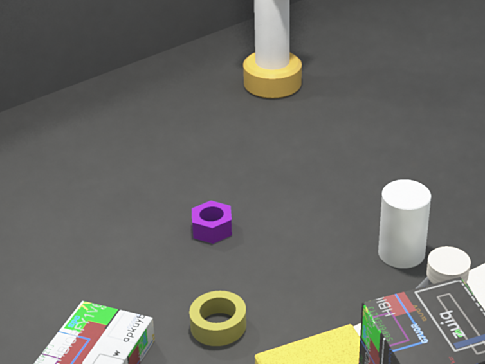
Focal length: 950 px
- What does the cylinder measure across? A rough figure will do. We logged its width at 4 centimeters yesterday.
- For the cylinder, the width is 4 centimeters.
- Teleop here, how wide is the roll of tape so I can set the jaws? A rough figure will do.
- The true width of the roll of tape is 4 centimeters.
